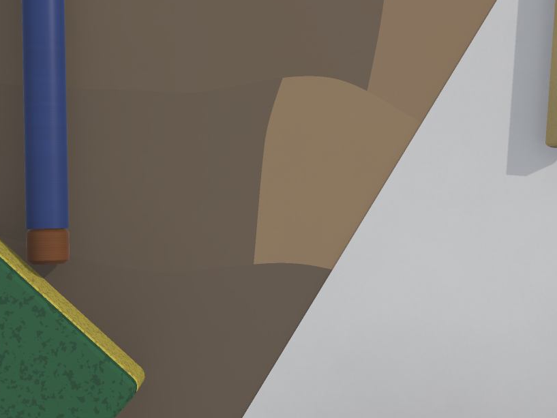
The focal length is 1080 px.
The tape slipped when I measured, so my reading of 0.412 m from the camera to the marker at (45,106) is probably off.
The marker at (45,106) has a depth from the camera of 0.276 m.
